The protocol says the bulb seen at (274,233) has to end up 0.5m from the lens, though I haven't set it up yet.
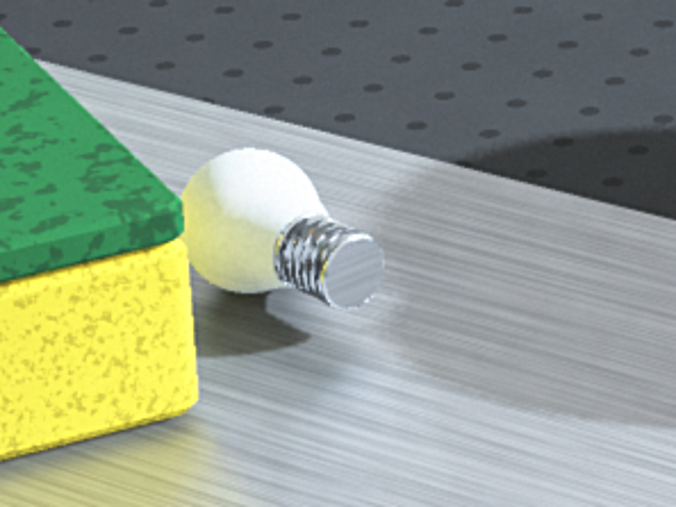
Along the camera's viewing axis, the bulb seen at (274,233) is 0.678m out.
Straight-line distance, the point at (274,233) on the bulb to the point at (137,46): 0.12m.
